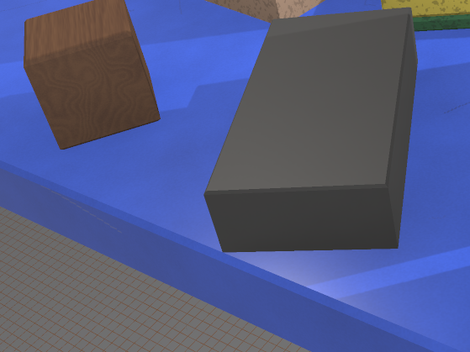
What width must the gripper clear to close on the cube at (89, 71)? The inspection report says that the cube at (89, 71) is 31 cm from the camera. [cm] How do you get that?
Distance = 31.0 cm (from the question)
Edges: (32, 88), (143, 54)
Apparent span = √((143 − 32)² + (88 − 54)²) = 116 px
Focal length ≈ 840 px
True span = distance × apparent span / focal length = 31.0 × 116 / 840 = 4.3 cm
